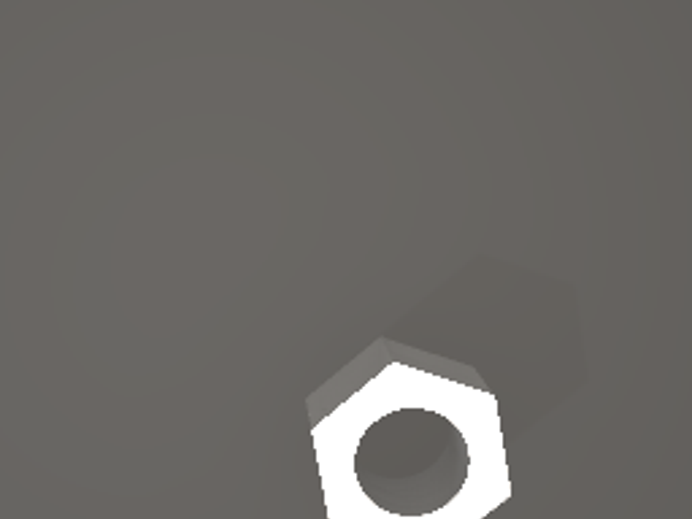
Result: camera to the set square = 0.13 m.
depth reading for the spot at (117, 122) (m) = 0.23
